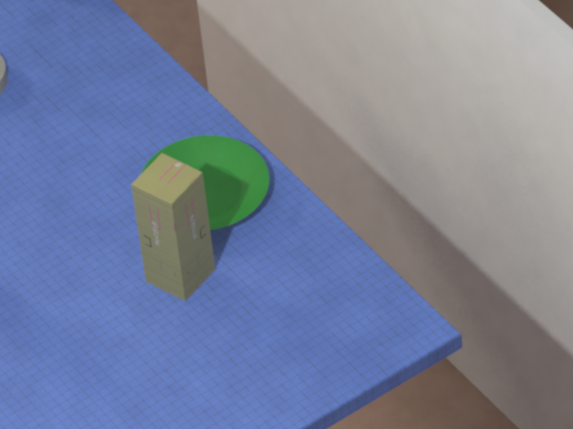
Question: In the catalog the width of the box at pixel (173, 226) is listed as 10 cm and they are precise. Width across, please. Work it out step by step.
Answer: Real size = 10.0 cm (your figure)
No estimate is needed, so the answer is 10.0 cm.
